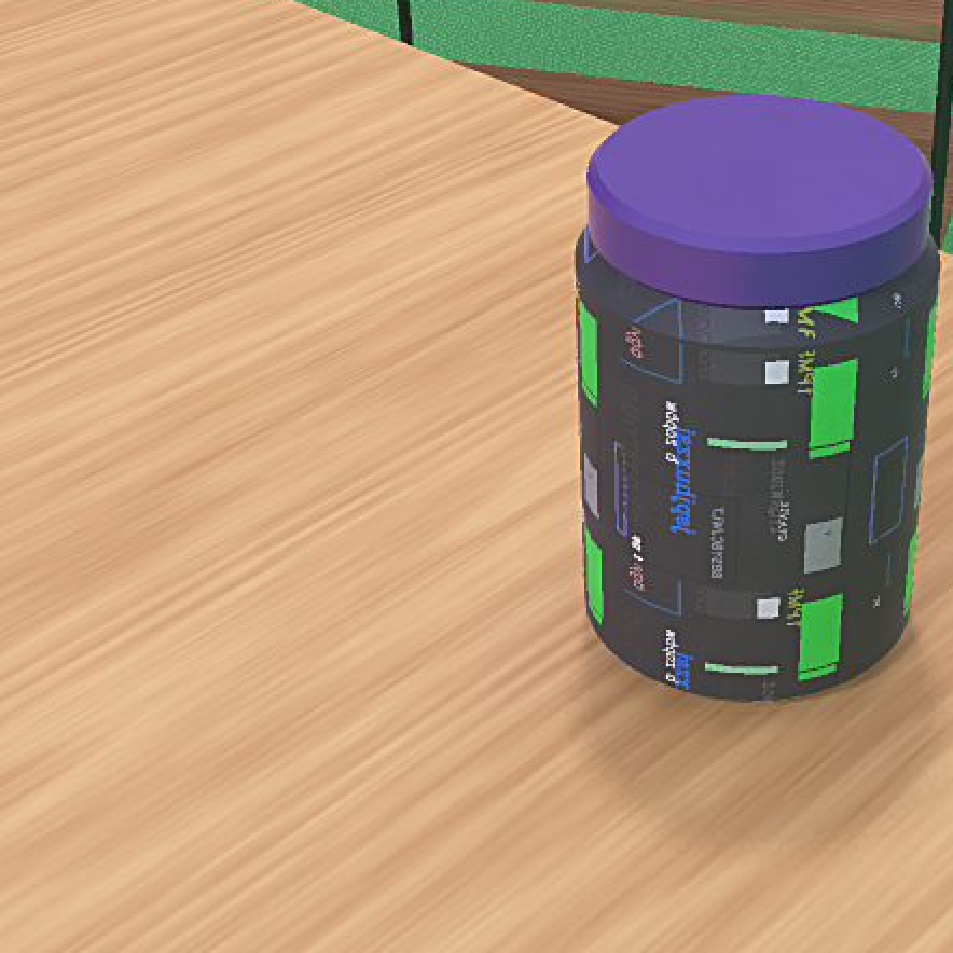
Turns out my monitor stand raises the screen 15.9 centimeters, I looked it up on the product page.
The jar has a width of 6.9 centimeters.
